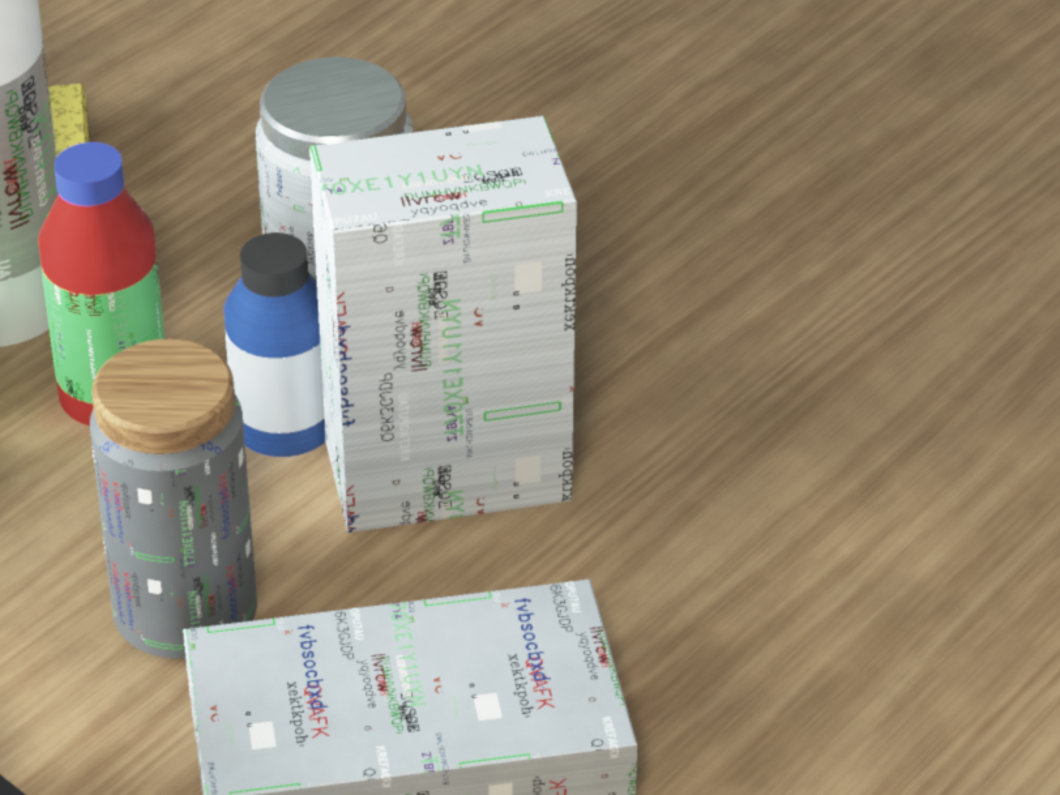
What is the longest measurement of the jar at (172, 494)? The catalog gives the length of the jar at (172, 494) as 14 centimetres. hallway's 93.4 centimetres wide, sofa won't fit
14 centimetres
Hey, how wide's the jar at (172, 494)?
6.9 centimetres
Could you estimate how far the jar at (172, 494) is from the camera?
132 centimetres
